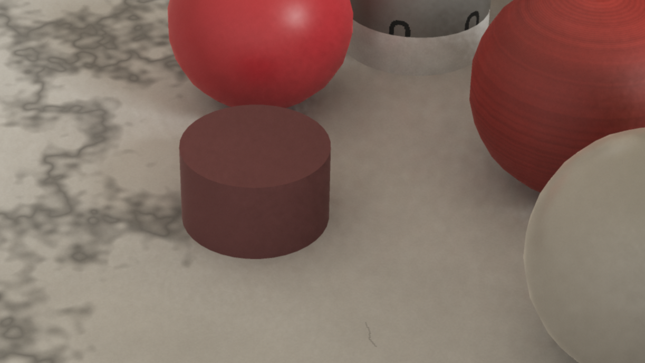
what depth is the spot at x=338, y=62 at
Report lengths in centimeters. approx. 50.6 cm
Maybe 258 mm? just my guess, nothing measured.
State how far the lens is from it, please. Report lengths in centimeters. approx. 50.6 cm
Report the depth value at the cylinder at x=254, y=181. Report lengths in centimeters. approx. 44.3 cm
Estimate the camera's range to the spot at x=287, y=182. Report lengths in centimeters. approx. 44.2 cm
